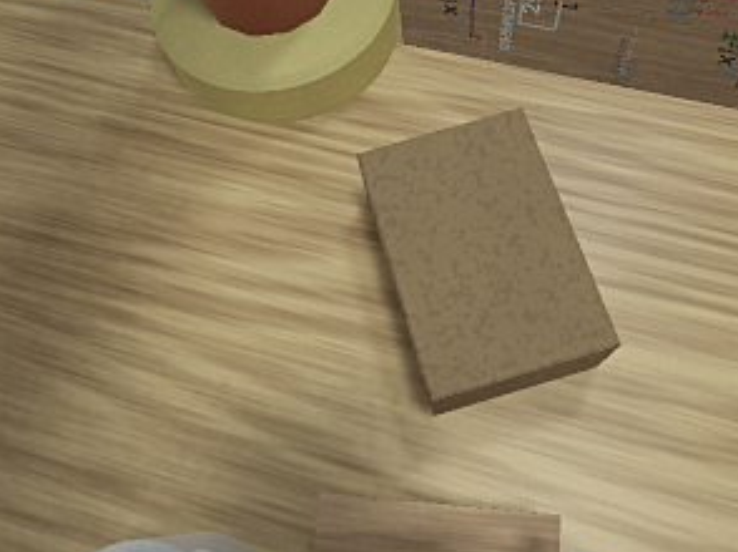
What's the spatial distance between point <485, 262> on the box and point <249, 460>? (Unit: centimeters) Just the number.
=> 9.3
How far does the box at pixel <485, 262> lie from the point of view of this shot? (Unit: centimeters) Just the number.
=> 15.6
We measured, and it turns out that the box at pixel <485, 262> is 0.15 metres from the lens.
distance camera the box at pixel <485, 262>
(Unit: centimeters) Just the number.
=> 15
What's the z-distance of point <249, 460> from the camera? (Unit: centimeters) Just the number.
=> 16.4
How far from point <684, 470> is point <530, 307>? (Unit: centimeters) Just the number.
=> 6.5
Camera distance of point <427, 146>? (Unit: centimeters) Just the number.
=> 16.6
